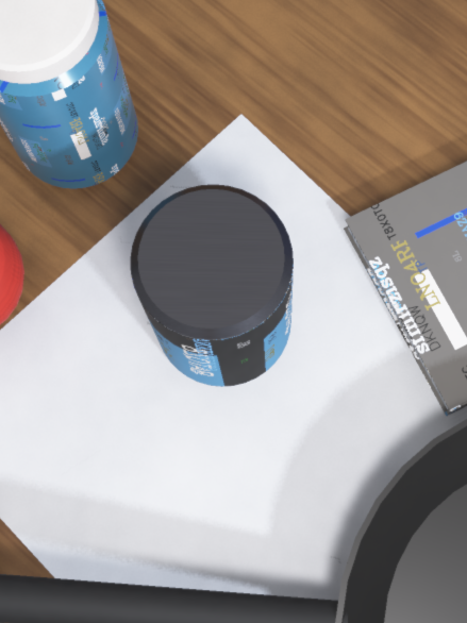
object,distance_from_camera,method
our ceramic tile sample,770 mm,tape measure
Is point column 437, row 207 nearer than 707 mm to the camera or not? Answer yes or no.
yes
